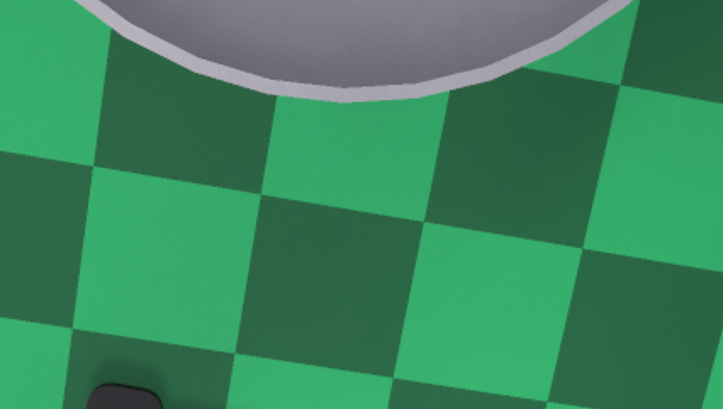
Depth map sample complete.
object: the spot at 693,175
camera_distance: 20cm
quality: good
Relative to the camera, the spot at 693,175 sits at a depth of 20cm.
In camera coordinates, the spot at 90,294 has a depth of 19cm.
